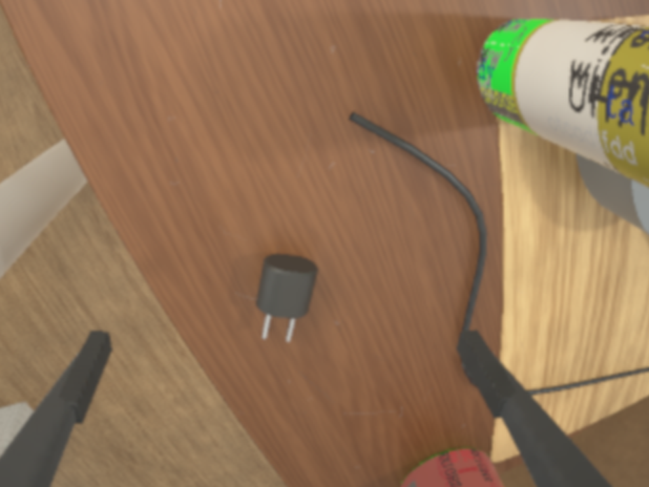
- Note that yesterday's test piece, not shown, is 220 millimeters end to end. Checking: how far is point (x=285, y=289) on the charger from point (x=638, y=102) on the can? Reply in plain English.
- Around 169 millimeters.
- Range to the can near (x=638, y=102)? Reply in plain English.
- Maybe 117 millimeters.
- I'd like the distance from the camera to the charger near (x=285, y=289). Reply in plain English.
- Somewhere near 231 millimeters.
